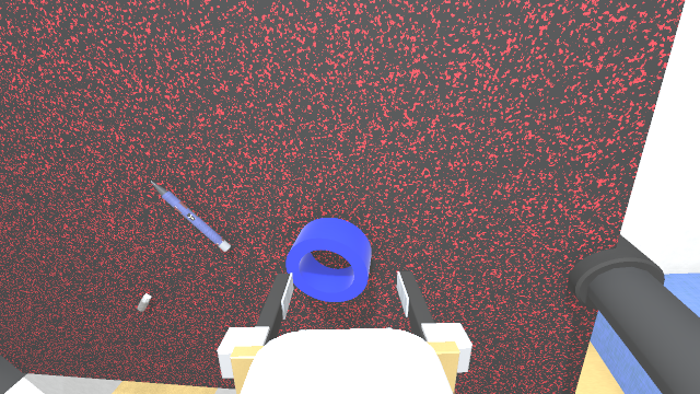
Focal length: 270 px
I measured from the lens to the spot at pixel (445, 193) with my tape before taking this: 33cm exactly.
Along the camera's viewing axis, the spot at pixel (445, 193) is 33cm out.
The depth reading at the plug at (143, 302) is 53cm.
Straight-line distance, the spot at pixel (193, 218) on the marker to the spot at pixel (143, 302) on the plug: 27.6cm.
